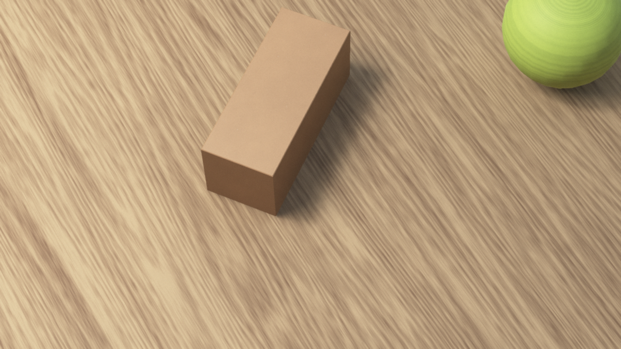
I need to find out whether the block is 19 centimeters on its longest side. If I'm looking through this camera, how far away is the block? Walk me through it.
Physical size: about 11.7 cm
Edges: (230, 198), (322, 21)
Apparent size = sqrt((322 - 230)^2 + (198 - 21)^2) = 199 px
Focal length: about 1400 px
Distance from the camera = focal length * physical size / apparent size = 1400 * 11.7 / 199 = 82.3 cm
